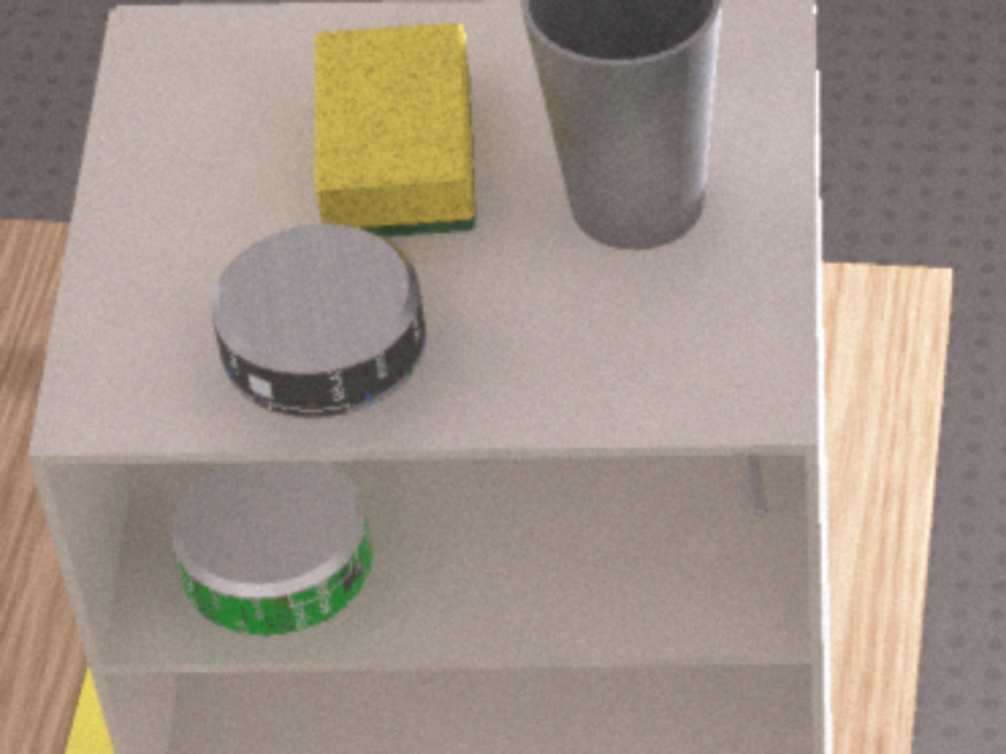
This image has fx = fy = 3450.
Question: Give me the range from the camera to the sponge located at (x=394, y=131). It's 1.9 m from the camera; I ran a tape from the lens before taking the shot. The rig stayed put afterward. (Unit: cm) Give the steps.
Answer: Depth ≈ 190.0 cm, as given
No estimate is needed, so the answer is 190.0 cm.
